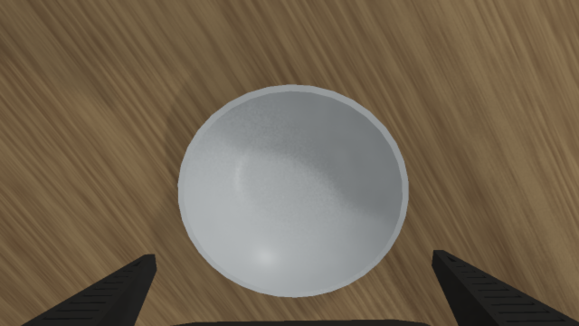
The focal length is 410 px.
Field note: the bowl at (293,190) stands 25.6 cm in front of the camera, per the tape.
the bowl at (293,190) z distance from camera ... 25.6 cm
